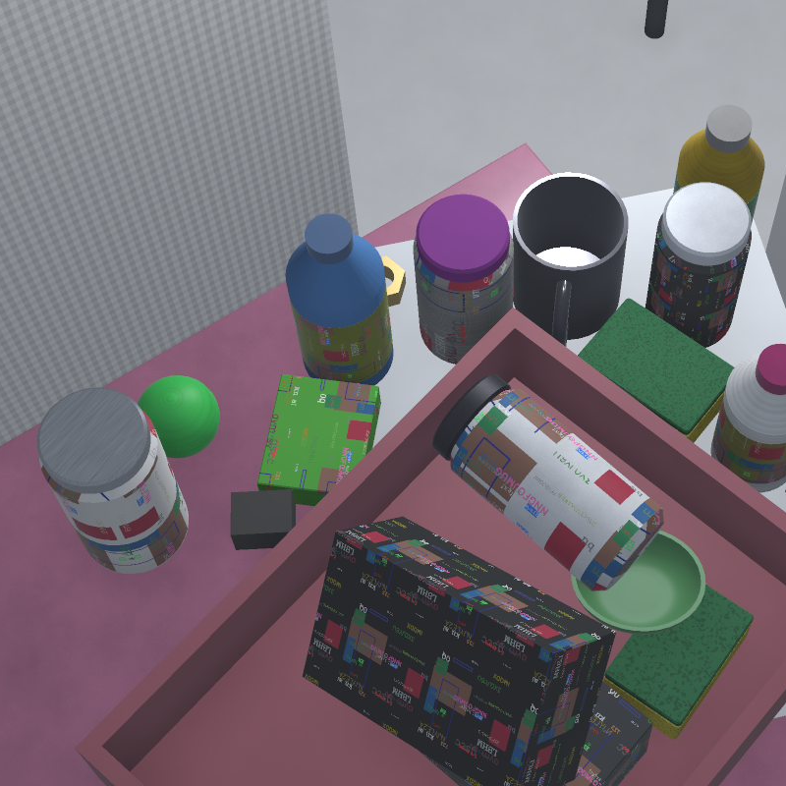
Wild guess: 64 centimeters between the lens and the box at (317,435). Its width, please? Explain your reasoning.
Distance: about 117.6 cm
Edges: (269, 430), (367, 451)
Apparent size = sqrt((367 - 269)^2 + (451 - 430)^2) = 100 px
Focal length: about 1730 px
Actual size = distance * apparent size / focal length = 117.6 * 100 / 1730 = 6.8 cm
